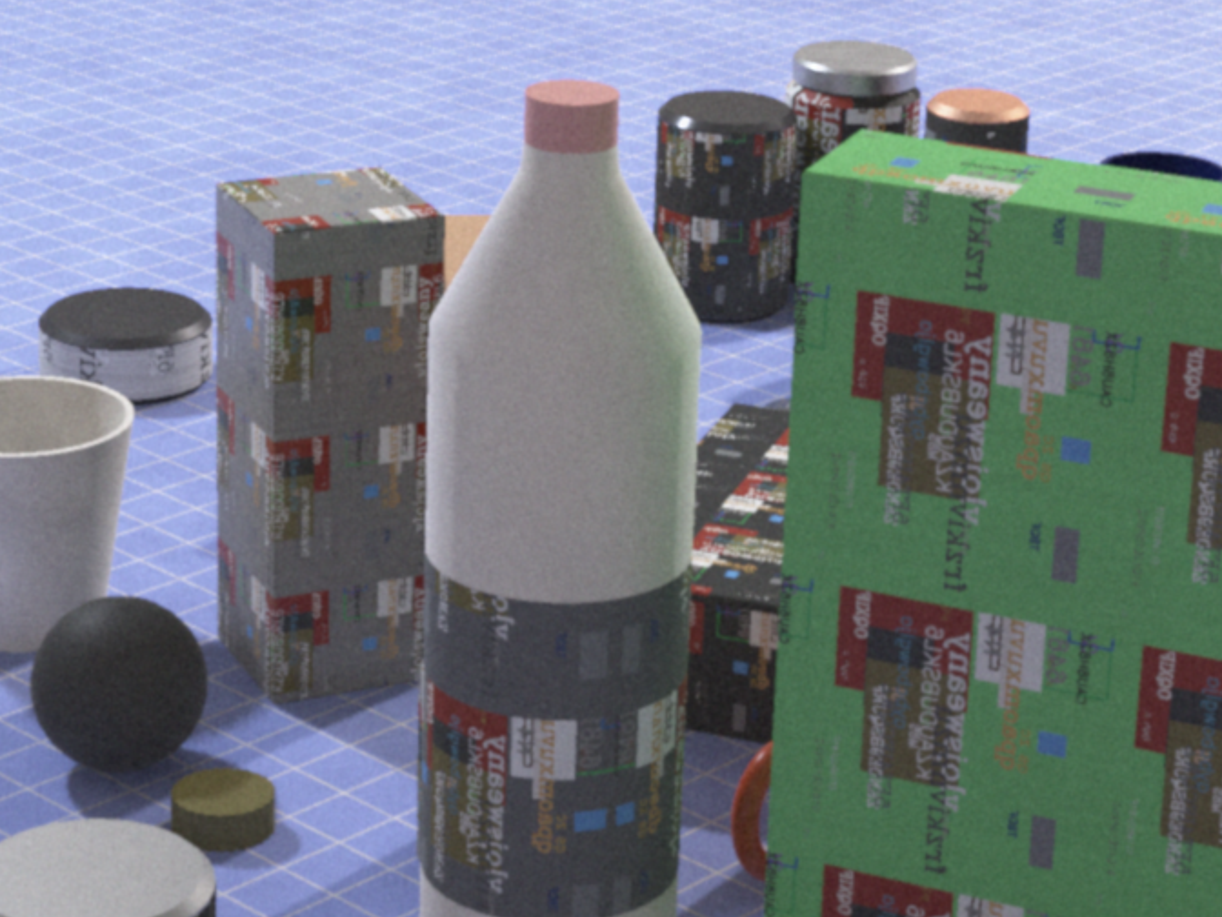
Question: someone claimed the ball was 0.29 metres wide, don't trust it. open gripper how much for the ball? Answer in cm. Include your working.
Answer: Distance from the camera ≈ 128.6 cm
Endpoints: (55, 747), (181, 621)
Size in pixels = √((181 − 55)² + (747 − 621)²) = 178 px
Focal length ≈ 3440 px
Actual size = distance from the camera × size in pixels / focal length = 128.6 × 178 / 3440 = 6.7 cm
